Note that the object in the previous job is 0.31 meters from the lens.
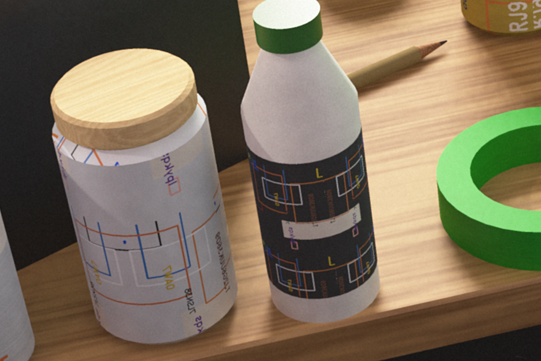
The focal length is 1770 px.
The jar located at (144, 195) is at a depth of 0.794 meters.
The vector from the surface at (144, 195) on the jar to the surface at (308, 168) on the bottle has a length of 0.075 meters.
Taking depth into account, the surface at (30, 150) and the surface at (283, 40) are 0.177 meters apart.
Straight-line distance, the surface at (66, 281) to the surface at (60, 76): 0.106 meters.
